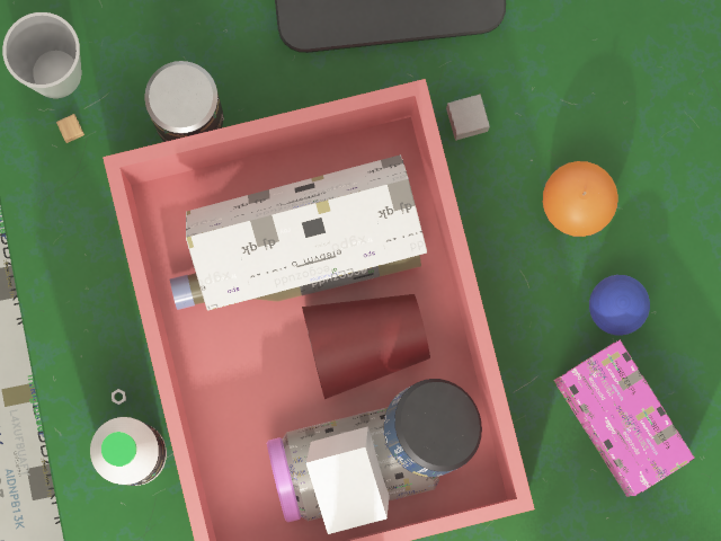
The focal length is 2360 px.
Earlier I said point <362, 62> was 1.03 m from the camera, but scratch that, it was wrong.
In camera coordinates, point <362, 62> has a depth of 2.26 m.
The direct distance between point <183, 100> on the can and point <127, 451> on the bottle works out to 0.32 m.
